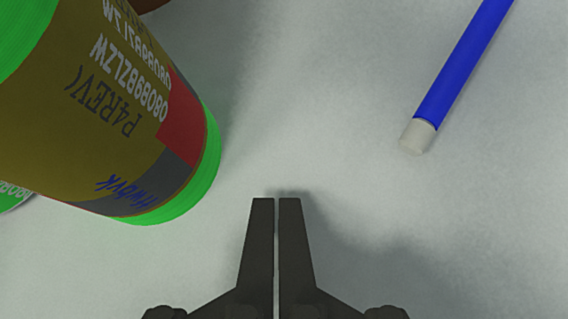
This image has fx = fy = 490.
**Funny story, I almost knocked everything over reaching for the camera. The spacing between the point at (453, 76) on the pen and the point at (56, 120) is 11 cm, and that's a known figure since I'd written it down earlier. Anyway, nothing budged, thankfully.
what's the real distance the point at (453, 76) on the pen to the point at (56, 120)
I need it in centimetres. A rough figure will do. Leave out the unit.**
11

